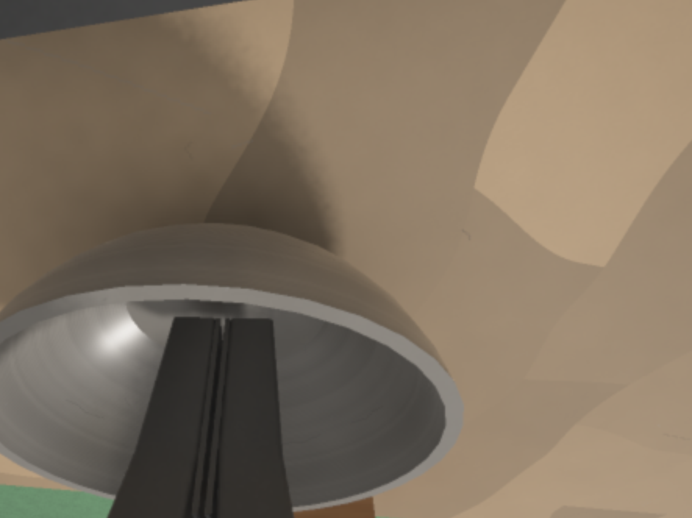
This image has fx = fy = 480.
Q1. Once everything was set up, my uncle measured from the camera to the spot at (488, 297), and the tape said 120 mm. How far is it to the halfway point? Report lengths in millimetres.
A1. It works out to 60 mm.

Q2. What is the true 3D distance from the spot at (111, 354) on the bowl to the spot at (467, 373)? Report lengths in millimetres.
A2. Straight line: 97 mm.

